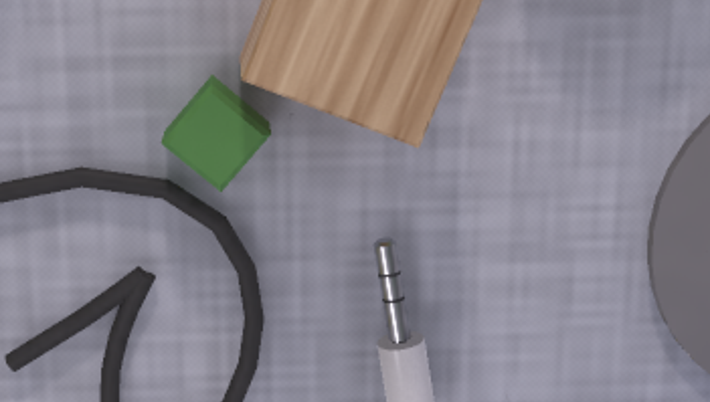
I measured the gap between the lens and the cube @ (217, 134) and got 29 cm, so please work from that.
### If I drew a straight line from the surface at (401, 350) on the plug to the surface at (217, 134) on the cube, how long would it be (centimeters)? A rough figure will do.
8

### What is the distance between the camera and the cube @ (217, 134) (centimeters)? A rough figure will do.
29

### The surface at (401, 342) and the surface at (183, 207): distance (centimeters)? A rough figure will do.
7

